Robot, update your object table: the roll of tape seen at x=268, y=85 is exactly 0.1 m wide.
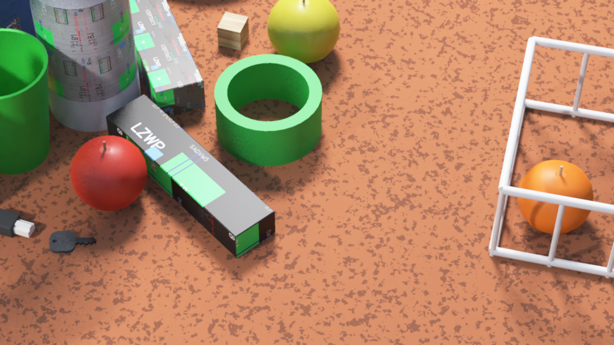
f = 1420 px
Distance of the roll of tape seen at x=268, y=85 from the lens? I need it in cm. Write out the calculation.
Actual span = 10.0 cm, as given
Endpoints: (215, 110), (321, 110)
Span in the image = 321 - 215 = 106 px
Depth = focal length * actual span / span in the image = 1420 * 10.0 / 106 = 134.0 cm
